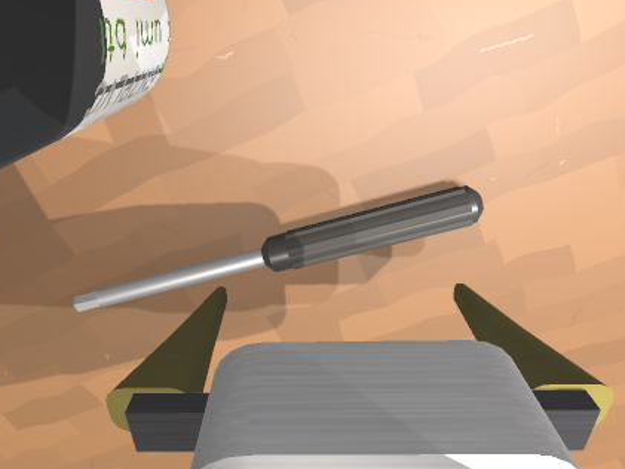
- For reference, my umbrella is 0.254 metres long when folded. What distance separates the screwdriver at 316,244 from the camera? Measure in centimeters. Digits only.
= 14.2
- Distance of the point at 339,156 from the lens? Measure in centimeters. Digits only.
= 14.2
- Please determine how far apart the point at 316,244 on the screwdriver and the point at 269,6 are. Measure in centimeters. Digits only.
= 7.6
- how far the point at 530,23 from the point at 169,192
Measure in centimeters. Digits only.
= 12.9
